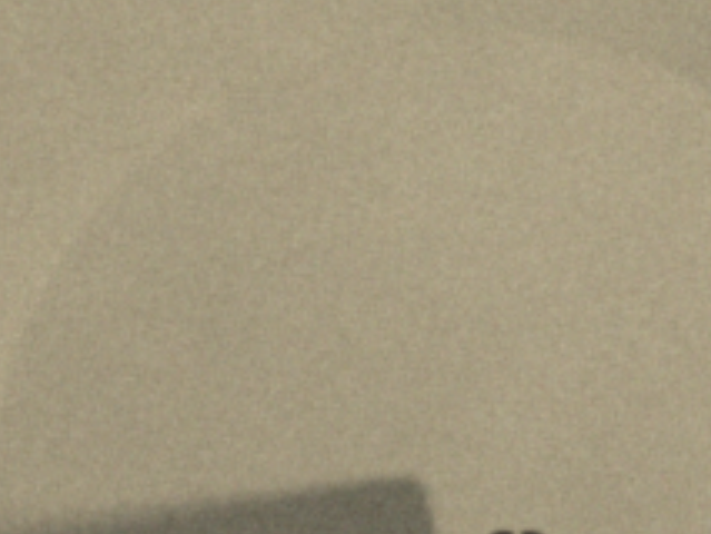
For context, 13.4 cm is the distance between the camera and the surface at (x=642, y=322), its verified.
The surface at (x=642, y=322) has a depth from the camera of 13.4 cm.
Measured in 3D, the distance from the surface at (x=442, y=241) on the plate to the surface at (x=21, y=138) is 4.7 cm.
